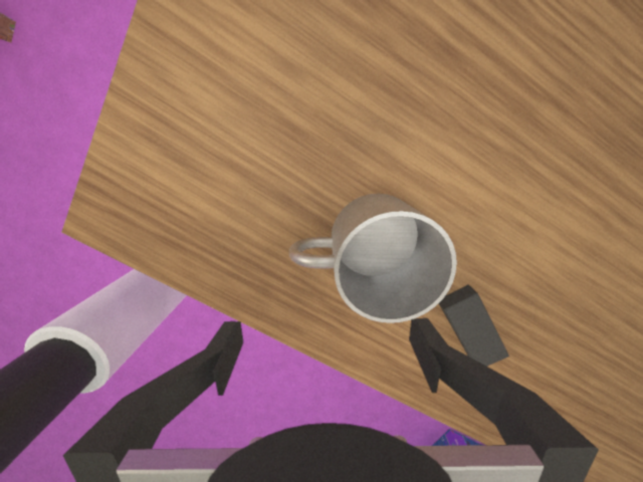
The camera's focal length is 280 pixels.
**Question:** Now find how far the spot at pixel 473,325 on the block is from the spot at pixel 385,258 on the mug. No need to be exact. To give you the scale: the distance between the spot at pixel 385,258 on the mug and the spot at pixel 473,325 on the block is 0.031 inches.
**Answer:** That 0.031 inches doesn't fit this picture. I'd estimate 4 inches.

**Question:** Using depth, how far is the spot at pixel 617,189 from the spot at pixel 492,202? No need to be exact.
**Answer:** Somewhere around 4 inches.

